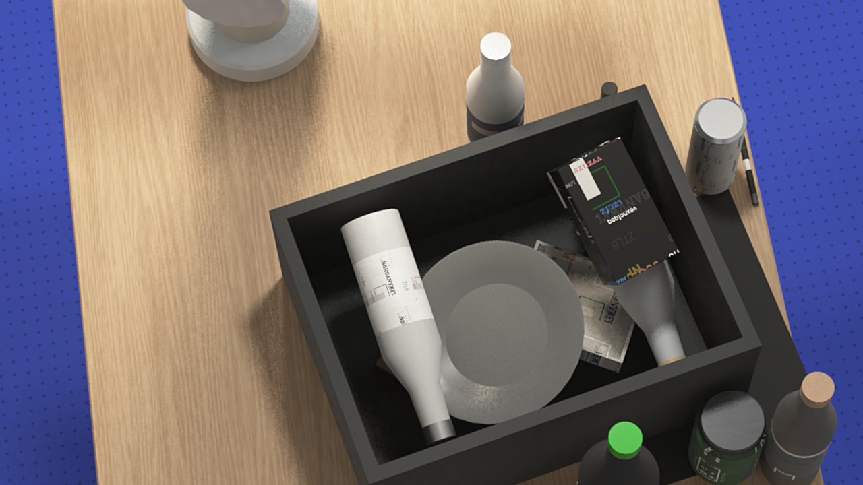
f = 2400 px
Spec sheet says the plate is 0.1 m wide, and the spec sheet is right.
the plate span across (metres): 0.1
